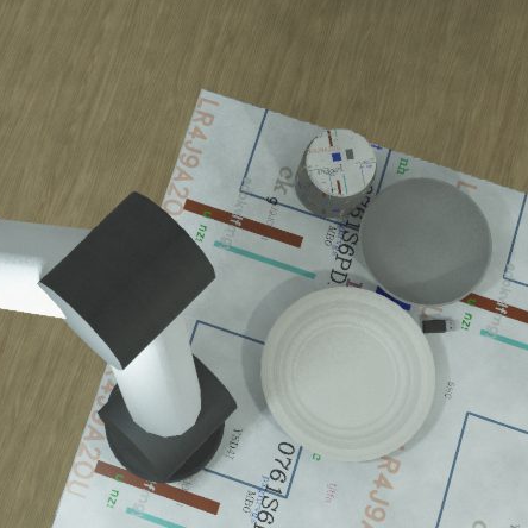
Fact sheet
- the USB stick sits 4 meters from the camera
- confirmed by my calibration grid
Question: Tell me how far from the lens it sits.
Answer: 4 meters.

